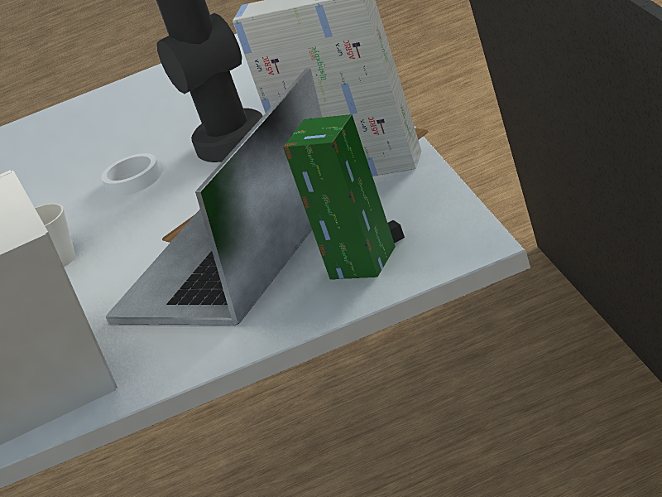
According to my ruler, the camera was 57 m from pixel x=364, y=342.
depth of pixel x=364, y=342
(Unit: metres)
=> About 3.33 m, going by the photo. Is 57 m a typo?
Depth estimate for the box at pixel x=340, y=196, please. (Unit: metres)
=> 2.07 m
